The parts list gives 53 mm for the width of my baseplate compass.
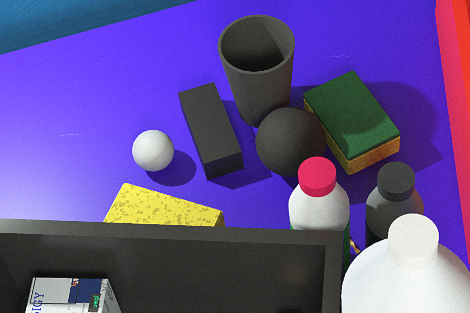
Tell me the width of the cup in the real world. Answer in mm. 66
